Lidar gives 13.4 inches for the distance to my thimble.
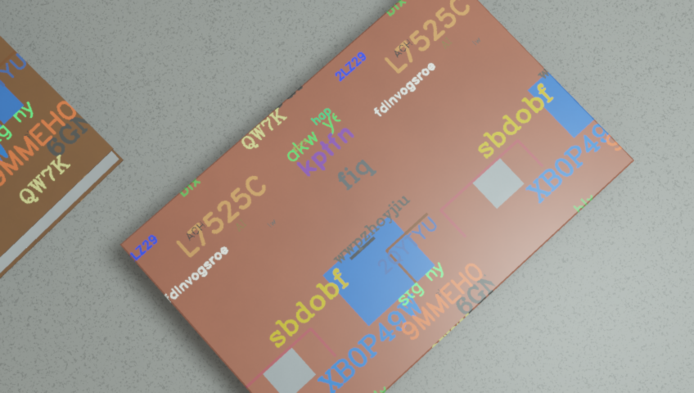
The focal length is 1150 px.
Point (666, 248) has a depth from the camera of 25 inches.
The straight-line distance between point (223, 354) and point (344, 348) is 2.5 inches.
